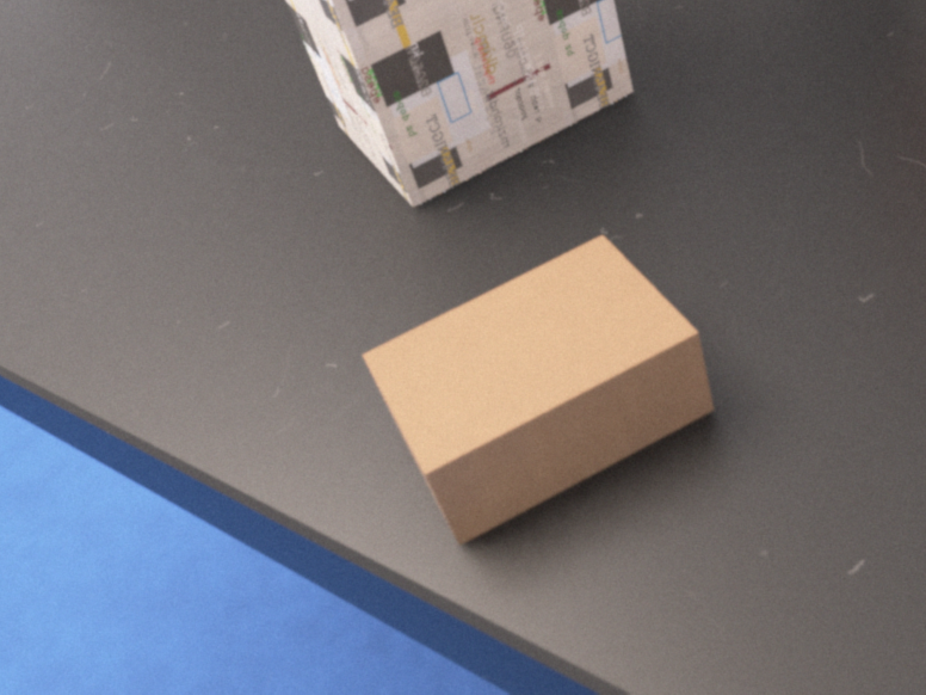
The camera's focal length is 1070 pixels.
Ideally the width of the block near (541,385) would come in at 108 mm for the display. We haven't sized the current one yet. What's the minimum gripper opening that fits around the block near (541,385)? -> 62 mm.
